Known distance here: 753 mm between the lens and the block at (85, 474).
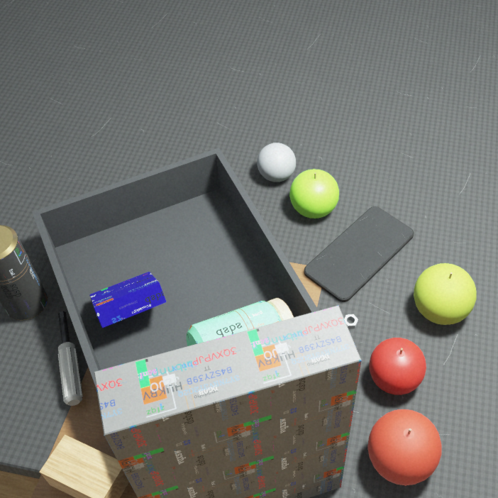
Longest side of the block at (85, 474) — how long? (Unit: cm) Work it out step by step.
Depth ≈ 75.3 cm (given)
Edge pixels: (50, 455), (123, 492)
Apparent size = √((123 − 50)² + (492 − 455)²) = 82 px
Focal length ≈ 710 px
Actual size = depth × apparent size ÷ focal length = 75.3 × 82 ÷ 710 = 8.7 cm
